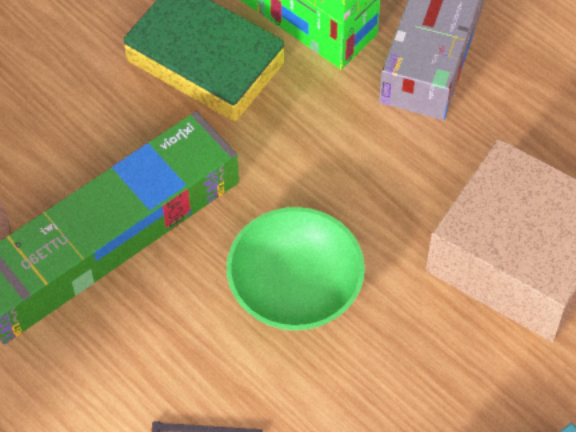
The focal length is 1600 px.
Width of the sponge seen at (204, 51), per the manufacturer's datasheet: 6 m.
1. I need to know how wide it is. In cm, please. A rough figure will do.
That 6 m doesn't fit this picture. I'd estimate 6 cm.
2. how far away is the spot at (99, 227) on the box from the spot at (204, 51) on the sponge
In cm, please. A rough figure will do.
15 cm
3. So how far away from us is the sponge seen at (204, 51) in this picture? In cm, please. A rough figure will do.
106 cm
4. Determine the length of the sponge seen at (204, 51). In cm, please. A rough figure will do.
10 cm
